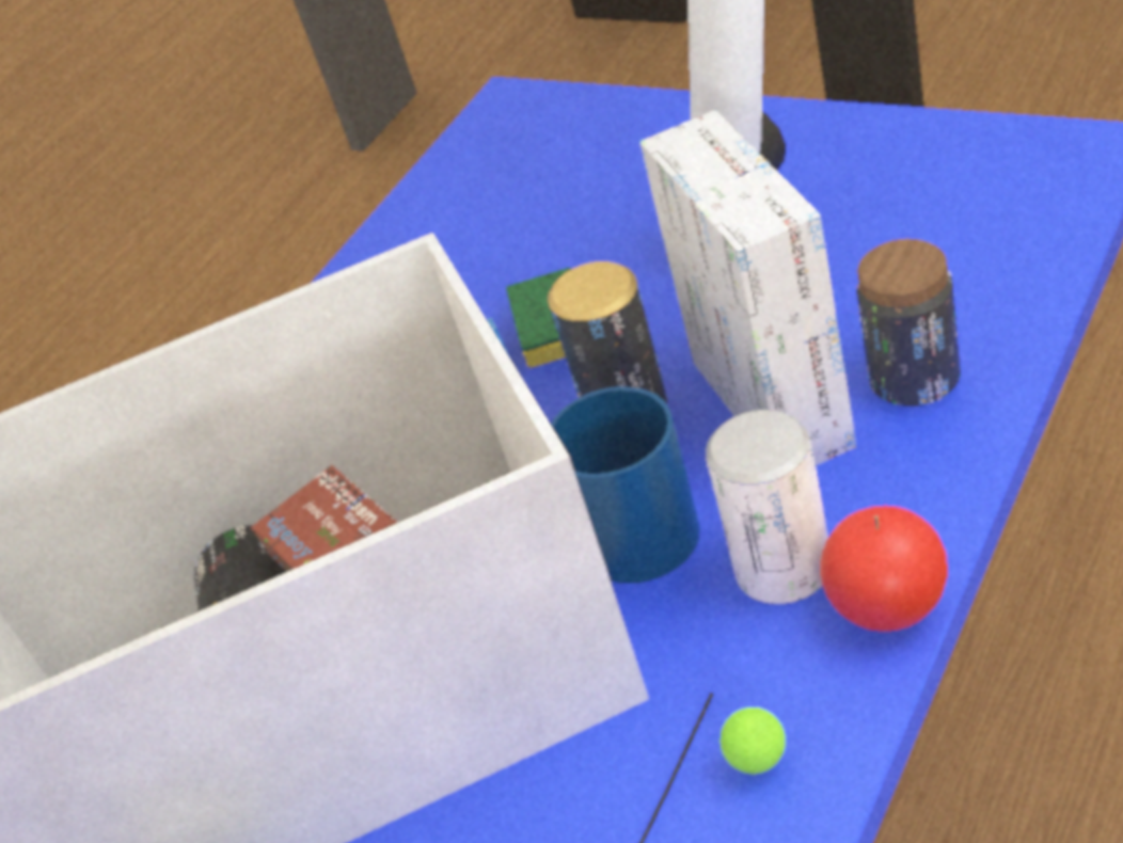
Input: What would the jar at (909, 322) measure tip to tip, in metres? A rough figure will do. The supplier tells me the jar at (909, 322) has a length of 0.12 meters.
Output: 0.12 meters.
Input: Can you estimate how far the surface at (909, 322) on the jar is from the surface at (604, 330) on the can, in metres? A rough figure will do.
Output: 0.21 meters.
